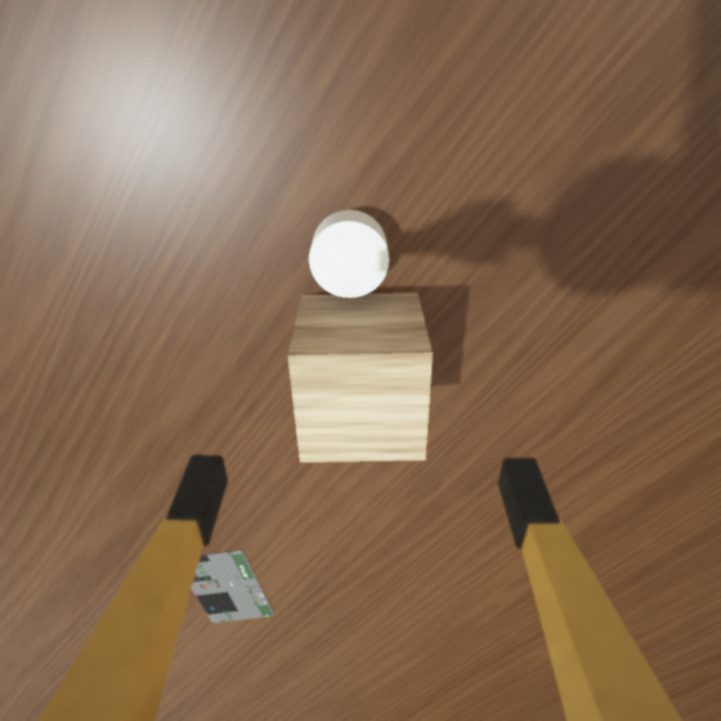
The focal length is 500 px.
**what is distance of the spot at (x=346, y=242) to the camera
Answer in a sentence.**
The camera is 225 mm from the spot at (x=346, y=242).

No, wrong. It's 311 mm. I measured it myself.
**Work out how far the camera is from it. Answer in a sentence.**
The camera is 311 mm from the spot at (x=346, y=242).

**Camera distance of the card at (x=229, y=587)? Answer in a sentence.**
The depth is 543 mm.

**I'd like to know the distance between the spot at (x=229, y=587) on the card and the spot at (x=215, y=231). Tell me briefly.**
Straight line: 398 mm.

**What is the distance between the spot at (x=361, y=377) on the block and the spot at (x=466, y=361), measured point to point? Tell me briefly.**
125 mm

